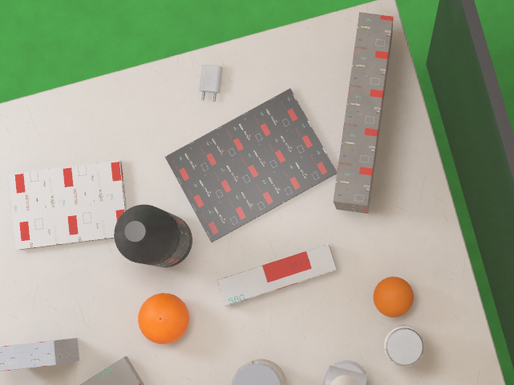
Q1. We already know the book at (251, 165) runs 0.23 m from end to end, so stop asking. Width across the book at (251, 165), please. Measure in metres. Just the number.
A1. 0.16

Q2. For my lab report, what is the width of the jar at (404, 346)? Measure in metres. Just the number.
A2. 0.06

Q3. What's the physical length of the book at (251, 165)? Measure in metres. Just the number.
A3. 0.23

